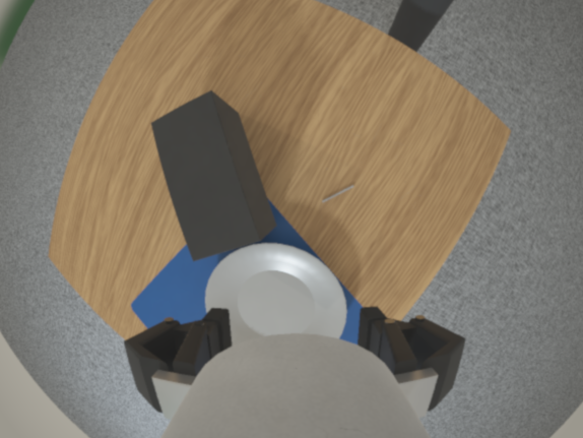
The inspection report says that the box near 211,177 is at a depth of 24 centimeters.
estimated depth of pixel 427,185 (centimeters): 30.7
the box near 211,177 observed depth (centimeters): 24
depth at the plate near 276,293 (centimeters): 34.4
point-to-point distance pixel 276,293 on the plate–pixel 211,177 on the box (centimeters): 18.7
